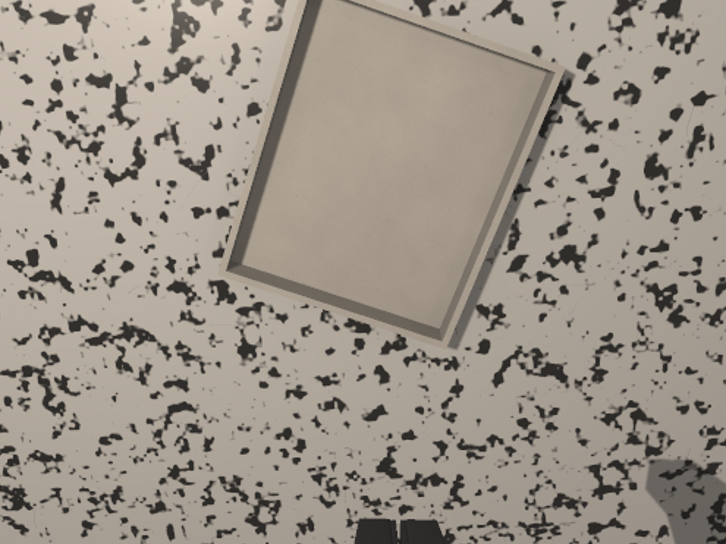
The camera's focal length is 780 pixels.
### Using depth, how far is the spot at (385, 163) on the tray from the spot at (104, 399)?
19.8 cm.

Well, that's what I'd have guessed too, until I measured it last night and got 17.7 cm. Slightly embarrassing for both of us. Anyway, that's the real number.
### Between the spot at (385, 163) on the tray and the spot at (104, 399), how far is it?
17.7 cm.

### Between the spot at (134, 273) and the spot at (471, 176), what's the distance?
15.6 cm.

